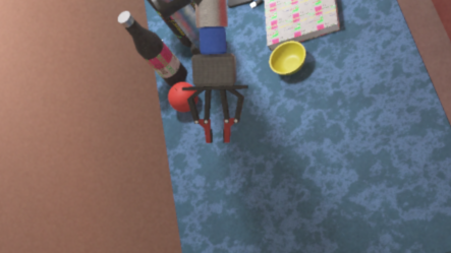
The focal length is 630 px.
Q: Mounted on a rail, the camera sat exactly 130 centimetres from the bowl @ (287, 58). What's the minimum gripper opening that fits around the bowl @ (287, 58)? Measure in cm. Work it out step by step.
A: Distance from the camera ≈ 130.0 cm, as given
Edges: (270, 58), (304, 58)
Apparent span = 304 − 270 = 34 px
True span = distance from the camera × apparent span / focal length = 130.0 × 34 / 630 = 7.0 cm
